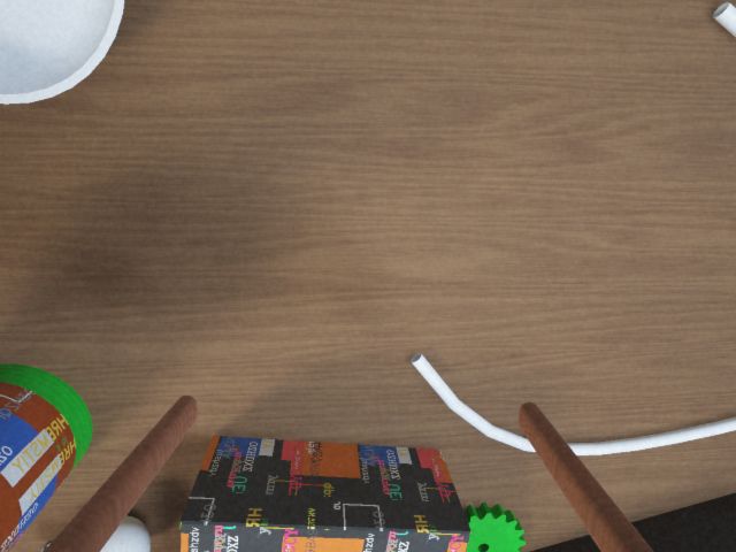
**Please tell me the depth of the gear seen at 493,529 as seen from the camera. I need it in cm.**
24.7 cm

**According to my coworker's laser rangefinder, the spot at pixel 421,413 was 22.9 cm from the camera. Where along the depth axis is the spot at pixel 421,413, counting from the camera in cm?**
22.9 cm

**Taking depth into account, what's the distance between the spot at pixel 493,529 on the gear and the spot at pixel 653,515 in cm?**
10.6 cm

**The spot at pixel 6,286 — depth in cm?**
19 cm

